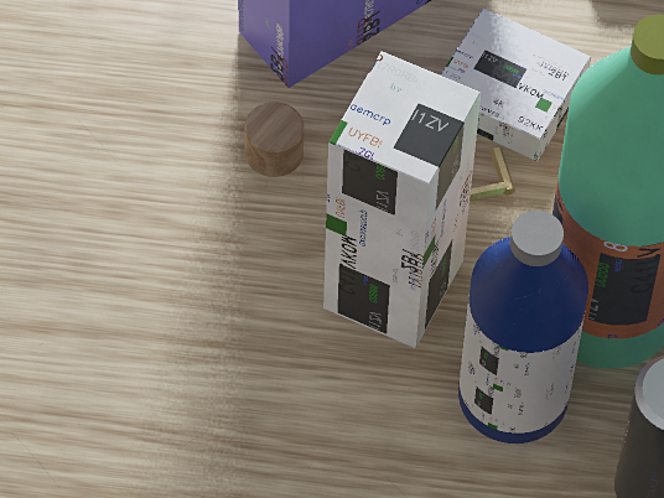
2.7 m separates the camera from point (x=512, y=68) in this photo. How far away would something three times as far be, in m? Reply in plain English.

It works out to 8.1 m.

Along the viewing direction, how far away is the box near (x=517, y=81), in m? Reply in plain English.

The camera is 2.69 m from the box near (x=517, y=81).

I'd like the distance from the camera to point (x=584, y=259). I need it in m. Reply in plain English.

Depth: 2.46 m.

